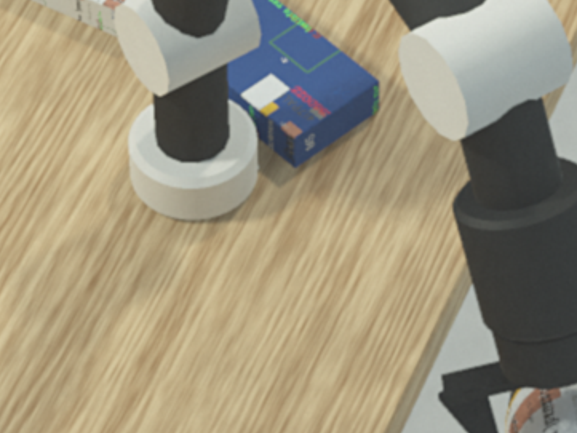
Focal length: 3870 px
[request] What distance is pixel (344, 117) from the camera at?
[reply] 2.22 m.
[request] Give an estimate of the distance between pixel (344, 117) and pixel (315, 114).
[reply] 0.02 m.
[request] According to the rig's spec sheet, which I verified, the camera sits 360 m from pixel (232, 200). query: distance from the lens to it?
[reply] That 360 m doesn't fit this picture. I'd estimate 2.19 m.
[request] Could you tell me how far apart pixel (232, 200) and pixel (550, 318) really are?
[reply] 0.38 m.
